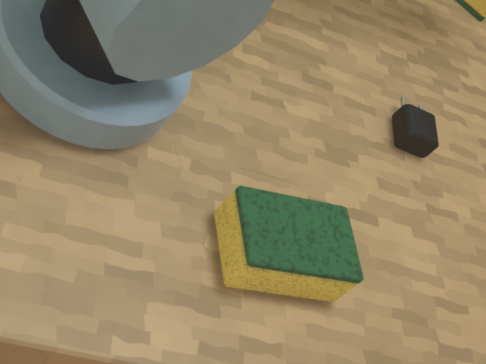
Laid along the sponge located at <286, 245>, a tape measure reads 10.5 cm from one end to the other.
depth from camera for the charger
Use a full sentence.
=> Measured from the camera, the charger is 80.3 cm away.
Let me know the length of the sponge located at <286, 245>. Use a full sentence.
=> Along its longest axis, the sponge located at <286, 245> measures 10.5 cm.
